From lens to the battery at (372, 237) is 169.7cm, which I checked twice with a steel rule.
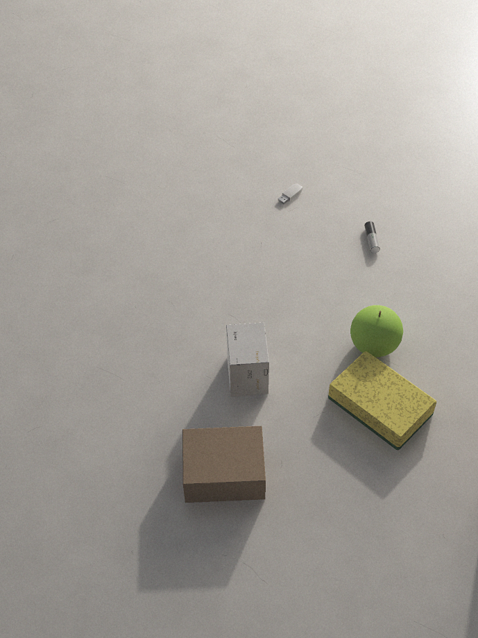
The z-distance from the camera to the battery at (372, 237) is 169.7cm.
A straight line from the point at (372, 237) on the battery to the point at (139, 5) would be 88.8cm long.
